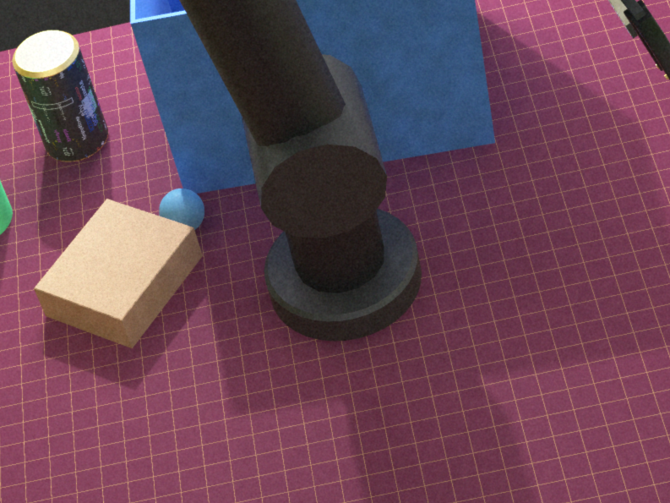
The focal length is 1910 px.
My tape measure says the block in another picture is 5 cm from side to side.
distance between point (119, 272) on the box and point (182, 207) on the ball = 9 cm
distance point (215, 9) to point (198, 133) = 36 cm
